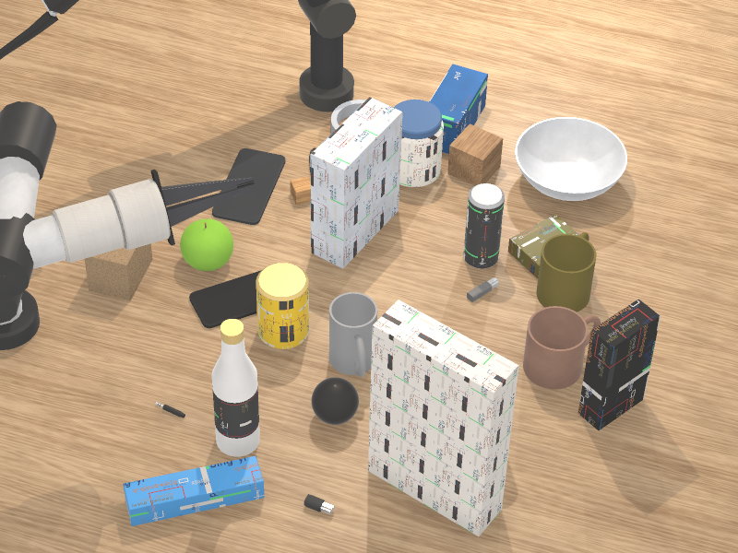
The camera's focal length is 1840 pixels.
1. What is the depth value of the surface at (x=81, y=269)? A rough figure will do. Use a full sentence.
The scene depth at the surface at (x=81, y=269) is 2.7m.
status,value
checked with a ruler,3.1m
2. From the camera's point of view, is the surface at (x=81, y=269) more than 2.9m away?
yep
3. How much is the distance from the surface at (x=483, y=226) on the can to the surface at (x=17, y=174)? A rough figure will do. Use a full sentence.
Measured in 3D, the distance from the surface at (x=483, y=226) on the can to the surface at (x=17, y=174) is 0.8m.
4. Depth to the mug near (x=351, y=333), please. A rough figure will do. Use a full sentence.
The distance from the camera to the mug near (x=351, y=333) is 2.9m.
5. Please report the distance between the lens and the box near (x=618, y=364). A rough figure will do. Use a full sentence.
In camera coordinates, the box near (x=618, y=364) has a depth of 2.8m.
